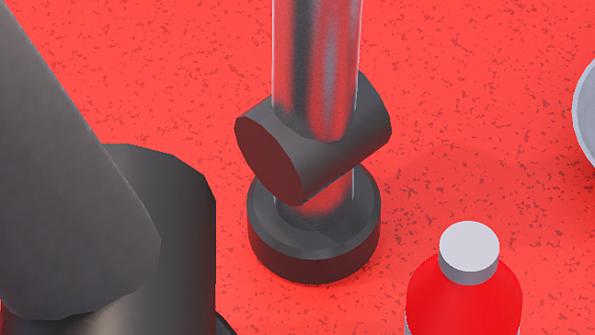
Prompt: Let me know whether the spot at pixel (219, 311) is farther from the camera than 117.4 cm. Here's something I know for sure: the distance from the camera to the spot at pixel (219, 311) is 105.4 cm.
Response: No

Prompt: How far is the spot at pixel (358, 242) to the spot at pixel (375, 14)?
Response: About 16.1 cm

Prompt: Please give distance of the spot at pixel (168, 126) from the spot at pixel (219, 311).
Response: About 11.2 cm

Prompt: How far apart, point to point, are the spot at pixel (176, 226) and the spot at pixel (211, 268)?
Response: About 2.9 cm

